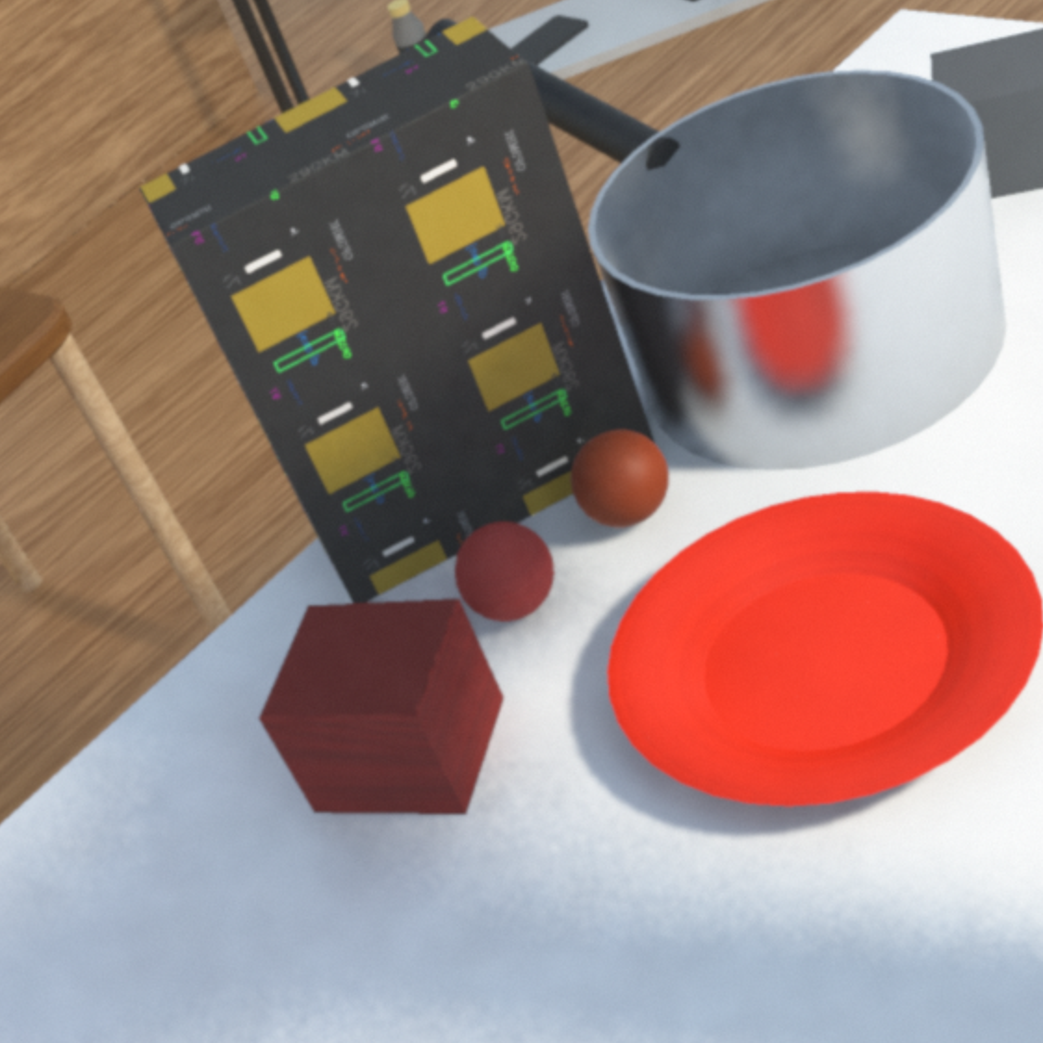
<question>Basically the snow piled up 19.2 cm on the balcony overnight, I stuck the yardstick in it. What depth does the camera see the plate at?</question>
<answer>69.9 cm</answer>
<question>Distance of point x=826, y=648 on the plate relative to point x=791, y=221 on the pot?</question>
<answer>27.6 cm</answer>
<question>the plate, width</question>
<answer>16.4 cm</answer>
